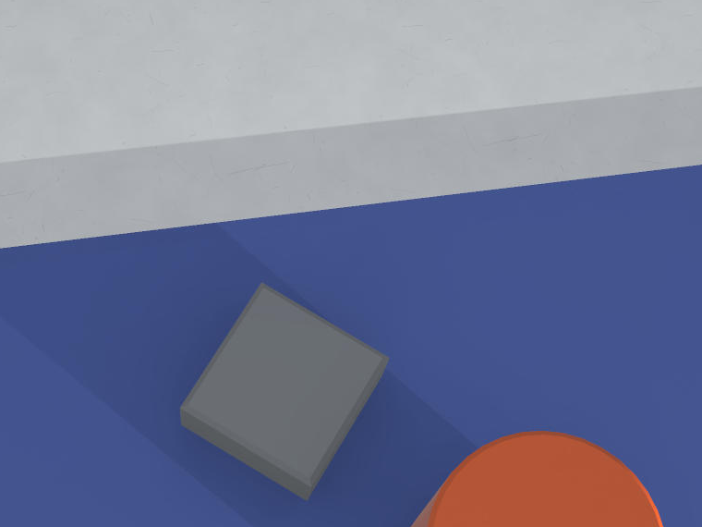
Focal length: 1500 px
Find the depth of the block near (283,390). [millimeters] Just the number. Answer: 334
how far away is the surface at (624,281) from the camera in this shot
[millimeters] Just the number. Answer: 370
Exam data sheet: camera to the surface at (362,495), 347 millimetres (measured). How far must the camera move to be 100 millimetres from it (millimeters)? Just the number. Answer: 247
